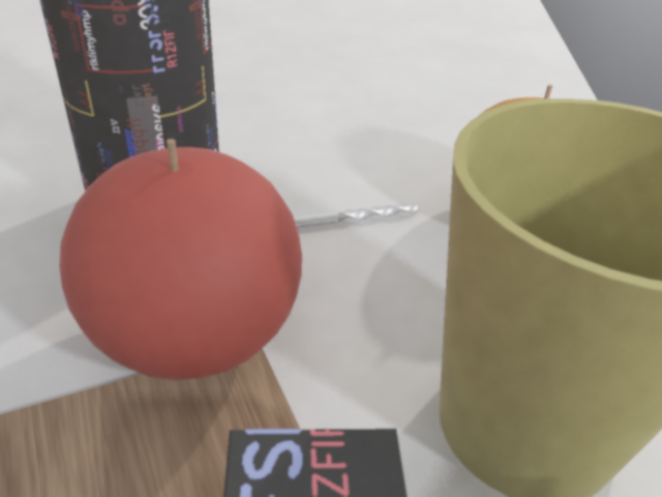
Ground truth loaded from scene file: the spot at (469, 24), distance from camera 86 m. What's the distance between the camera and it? About 0.56 m, going by the photo. Is 86 m a typo?
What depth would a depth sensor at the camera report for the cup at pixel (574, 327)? Roughly 0.14 m.
